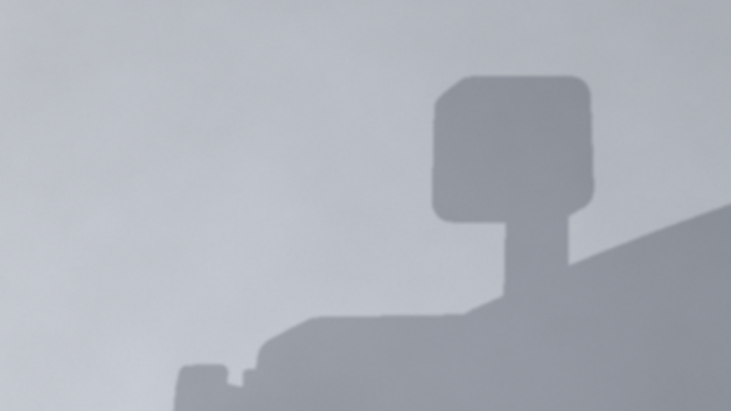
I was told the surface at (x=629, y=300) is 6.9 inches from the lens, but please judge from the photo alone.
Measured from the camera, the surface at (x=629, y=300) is 9.1 inches away.
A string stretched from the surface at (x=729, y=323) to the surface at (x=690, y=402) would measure 1 inch.
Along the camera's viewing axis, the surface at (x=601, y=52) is 10.5 inches out.
